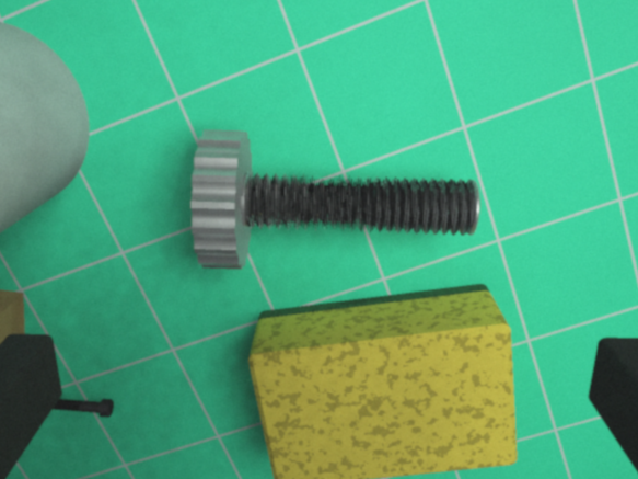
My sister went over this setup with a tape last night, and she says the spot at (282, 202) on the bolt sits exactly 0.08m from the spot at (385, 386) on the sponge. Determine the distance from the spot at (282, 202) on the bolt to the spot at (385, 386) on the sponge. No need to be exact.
0.08m
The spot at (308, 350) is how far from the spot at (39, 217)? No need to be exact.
0.12m
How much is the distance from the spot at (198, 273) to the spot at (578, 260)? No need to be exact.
0.16m
